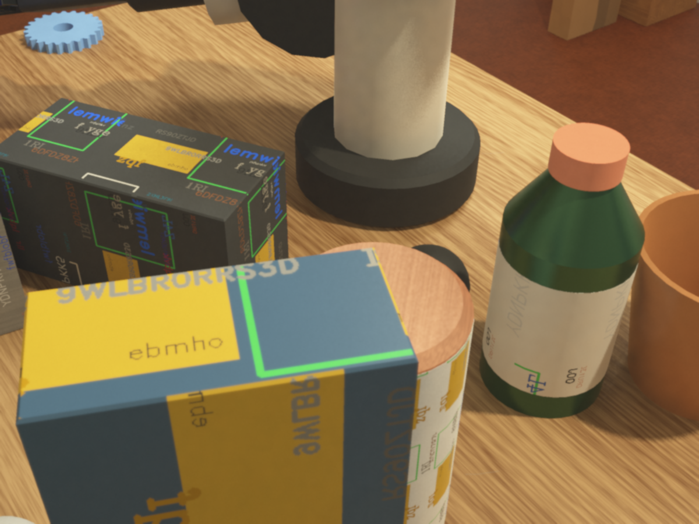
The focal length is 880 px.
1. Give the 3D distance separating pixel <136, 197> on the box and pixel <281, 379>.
24.1 centimeters
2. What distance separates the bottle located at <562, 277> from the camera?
35.8 centimeters
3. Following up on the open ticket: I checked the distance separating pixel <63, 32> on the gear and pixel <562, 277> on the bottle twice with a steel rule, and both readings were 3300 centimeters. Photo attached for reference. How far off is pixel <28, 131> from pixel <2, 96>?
20 centimeters
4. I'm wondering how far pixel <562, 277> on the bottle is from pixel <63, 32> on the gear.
I think there's been a mix-up: it looks like 49.4 centimeters, not 3300 centimeters.
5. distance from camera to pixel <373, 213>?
51.1 centimeters
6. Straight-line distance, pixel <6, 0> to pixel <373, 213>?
24.1 centimeters
